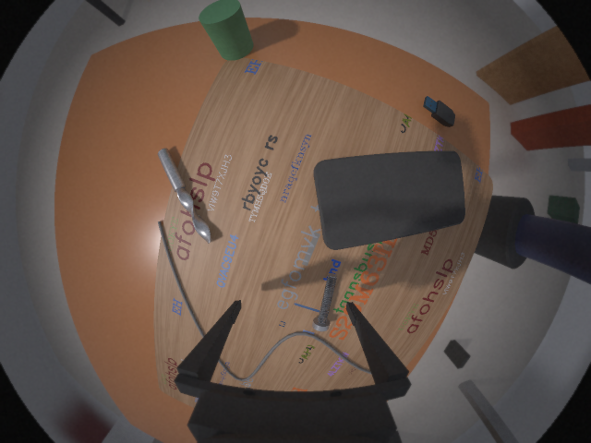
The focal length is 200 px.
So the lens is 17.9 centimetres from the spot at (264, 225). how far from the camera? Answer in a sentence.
You said it's 17.9 centimetres.
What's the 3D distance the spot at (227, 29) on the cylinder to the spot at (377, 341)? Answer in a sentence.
I get 25.7 centimetres.
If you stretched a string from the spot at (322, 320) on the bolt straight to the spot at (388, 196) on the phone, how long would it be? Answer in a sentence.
It comes to 13.1 centimetres.
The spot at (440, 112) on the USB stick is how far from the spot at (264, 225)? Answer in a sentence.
I get 21 centimetres.
